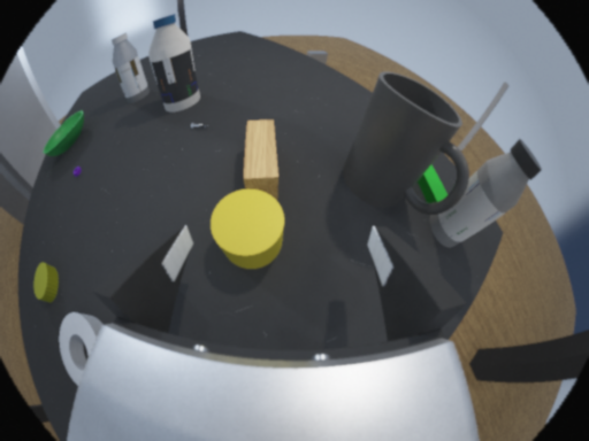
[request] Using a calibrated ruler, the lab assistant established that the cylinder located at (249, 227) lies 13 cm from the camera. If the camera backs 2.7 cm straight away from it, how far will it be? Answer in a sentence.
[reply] It works out to 15.7 cm.
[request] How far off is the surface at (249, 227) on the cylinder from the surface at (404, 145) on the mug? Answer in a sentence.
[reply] It comes to 12.4 cm.
